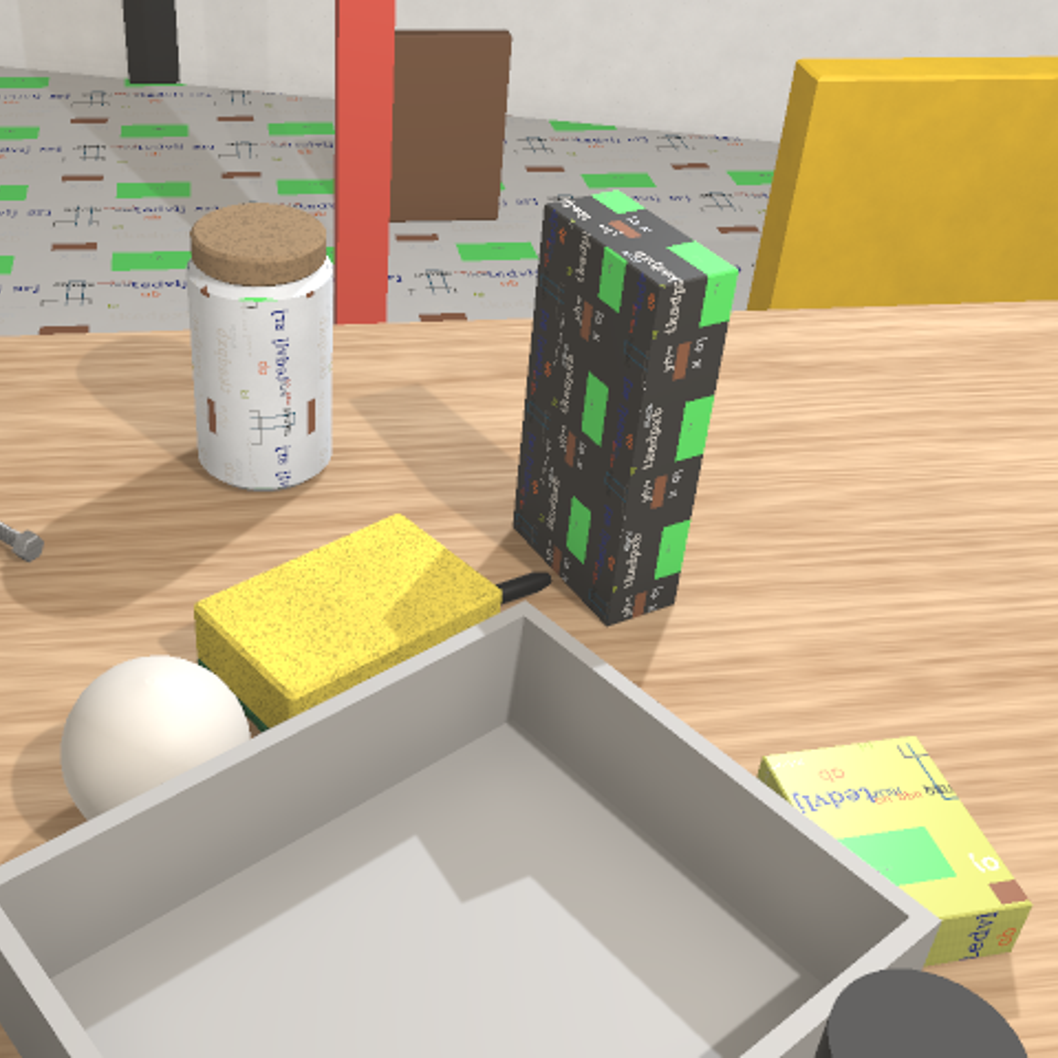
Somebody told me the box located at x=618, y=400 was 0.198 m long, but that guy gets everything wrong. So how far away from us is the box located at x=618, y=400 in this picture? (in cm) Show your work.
Actual span ≈ 18.6 cm
Opposite edges: (602, 622), (644, 207)
Span in pixels = sqrt((644 - 602)^2 + (622 - 207)^2) = 417 px
Focal length ≈ 1400 px
Depth = focal length * actual span / span in pixels = 1400 * 18.6 / 417 = 62.4 cm
